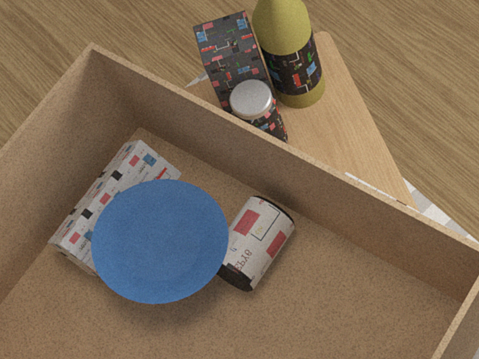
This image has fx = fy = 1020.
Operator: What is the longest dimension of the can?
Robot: About 0.12 m
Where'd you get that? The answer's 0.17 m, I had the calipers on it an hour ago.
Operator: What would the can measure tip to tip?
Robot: 0.17 m
